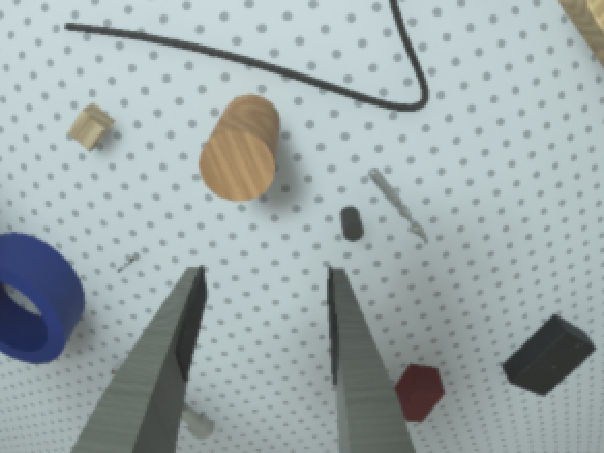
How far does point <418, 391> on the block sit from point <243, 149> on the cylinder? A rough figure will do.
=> Roughly 27 cm.
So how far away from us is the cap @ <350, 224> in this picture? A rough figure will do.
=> Roughly 30 cm.
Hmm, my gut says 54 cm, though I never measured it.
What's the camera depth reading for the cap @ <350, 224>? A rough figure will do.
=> Roughly 30 cm.
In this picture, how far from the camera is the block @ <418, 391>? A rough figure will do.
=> Roughly 37 cm.
